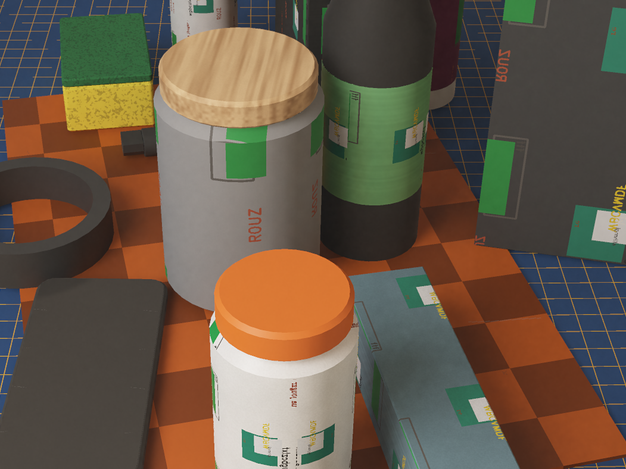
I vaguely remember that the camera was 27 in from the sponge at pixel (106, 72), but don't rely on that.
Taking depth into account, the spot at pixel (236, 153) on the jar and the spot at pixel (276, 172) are 0.9 in apart.
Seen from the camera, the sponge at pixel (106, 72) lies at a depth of 30.8 in.
